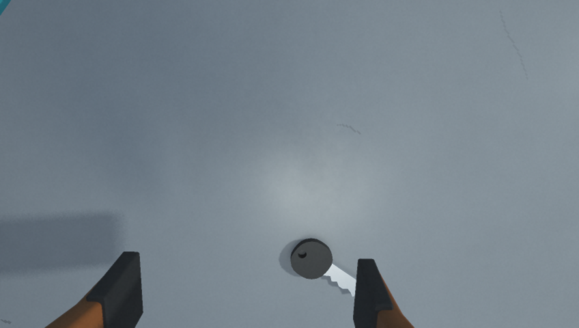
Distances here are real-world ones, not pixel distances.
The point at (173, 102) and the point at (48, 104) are 5 cm apart.
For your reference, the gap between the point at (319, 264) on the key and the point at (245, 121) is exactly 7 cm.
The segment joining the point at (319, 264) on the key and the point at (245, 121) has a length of 7 cm.
